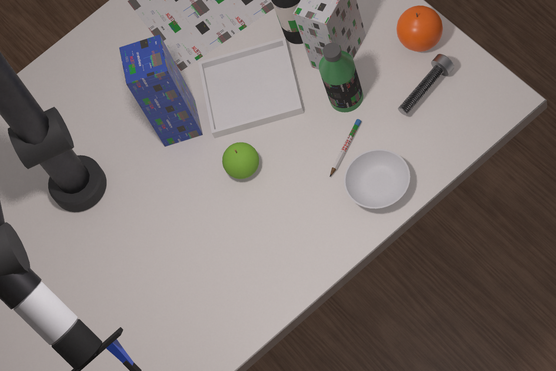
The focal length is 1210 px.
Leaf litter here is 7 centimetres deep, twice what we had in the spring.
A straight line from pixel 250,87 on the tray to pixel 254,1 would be 19 centimetres long.
